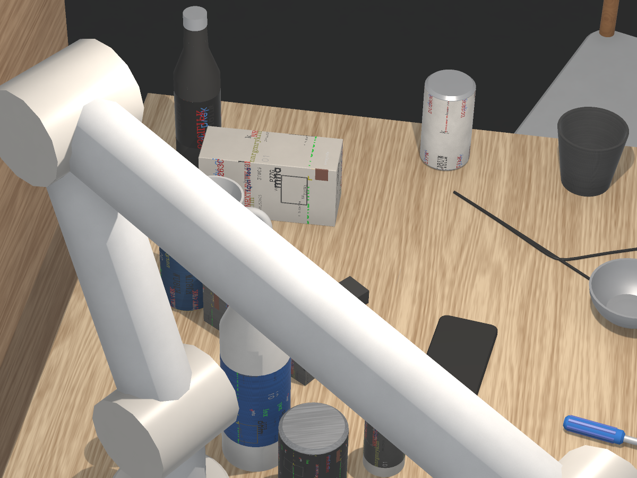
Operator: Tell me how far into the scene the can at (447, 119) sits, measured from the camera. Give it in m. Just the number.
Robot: 2.38
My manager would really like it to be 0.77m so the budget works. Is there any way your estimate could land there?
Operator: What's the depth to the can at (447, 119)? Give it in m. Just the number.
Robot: 2.38
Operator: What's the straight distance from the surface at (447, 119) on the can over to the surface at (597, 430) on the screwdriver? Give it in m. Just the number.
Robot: 0.5
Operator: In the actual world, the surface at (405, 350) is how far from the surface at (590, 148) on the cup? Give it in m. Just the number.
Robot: 0.85
